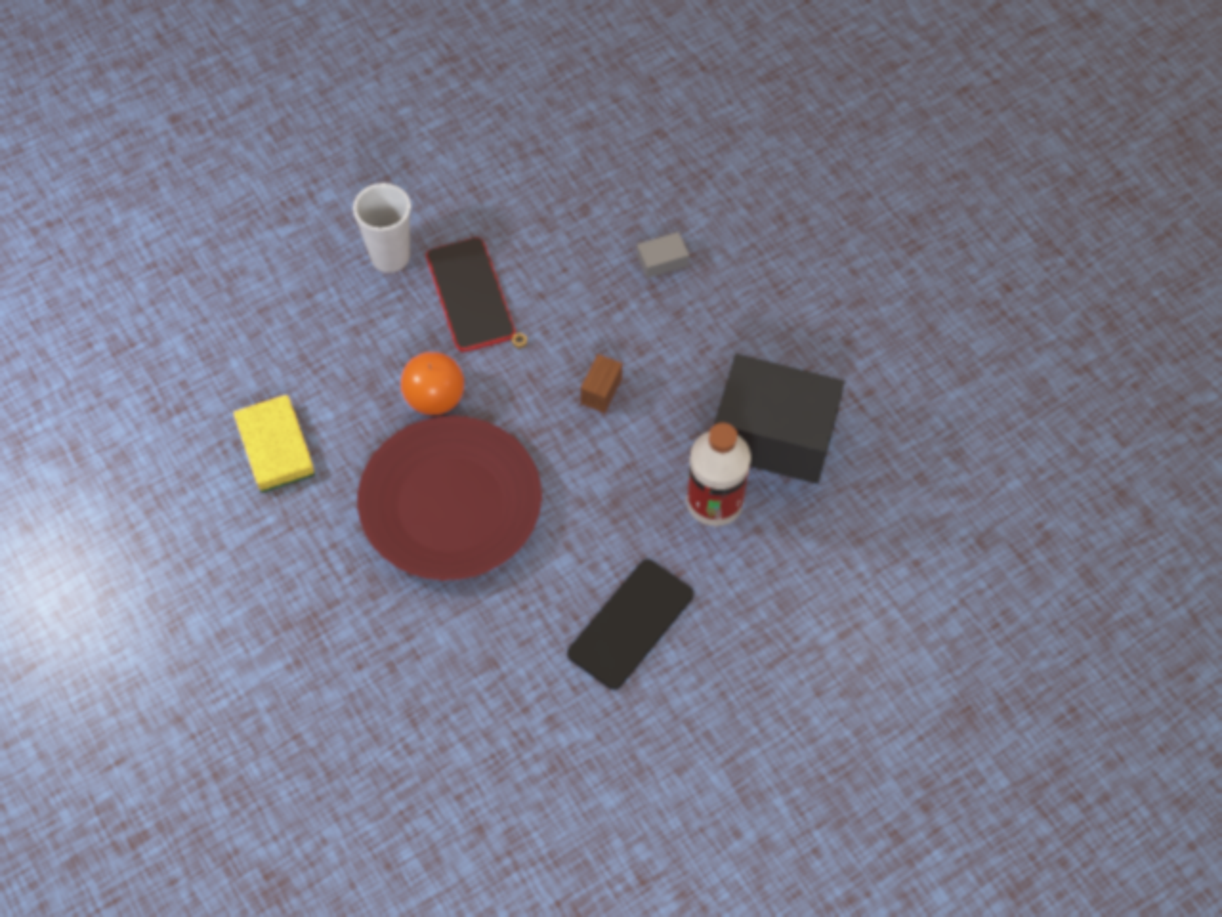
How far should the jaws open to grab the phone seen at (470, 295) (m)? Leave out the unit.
0.07
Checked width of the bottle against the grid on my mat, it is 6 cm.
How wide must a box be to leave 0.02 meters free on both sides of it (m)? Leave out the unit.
0.1
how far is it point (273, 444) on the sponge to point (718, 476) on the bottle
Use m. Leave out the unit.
0.52
